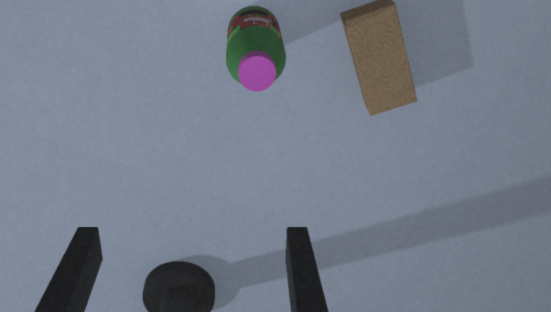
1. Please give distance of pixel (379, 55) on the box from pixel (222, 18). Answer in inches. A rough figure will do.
6 in
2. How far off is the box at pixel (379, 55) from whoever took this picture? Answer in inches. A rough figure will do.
21 in
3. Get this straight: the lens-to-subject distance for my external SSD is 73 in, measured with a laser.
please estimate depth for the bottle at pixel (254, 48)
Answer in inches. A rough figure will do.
18 in
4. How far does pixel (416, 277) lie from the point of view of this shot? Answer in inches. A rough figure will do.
28 in
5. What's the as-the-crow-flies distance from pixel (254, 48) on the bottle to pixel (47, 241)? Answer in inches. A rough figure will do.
15 in
